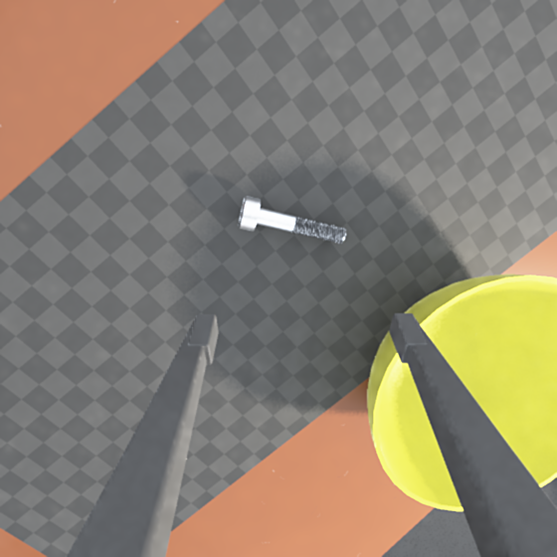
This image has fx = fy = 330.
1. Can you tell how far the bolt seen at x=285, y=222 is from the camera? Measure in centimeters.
23.2
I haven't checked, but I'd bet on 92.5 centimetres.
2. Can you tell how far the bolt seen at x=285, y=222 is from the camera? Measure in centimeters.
23.2
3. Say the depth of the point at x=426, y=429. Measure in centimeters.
29.3
